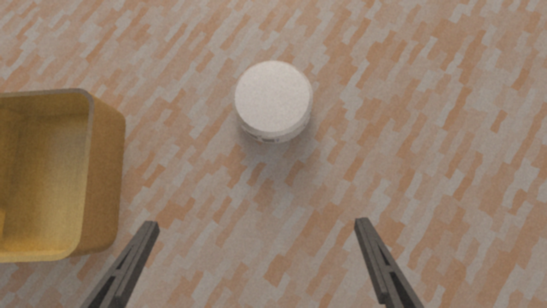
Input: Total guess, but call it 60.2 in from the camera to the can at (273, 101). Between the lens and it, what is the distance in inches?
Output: 11.7 in.
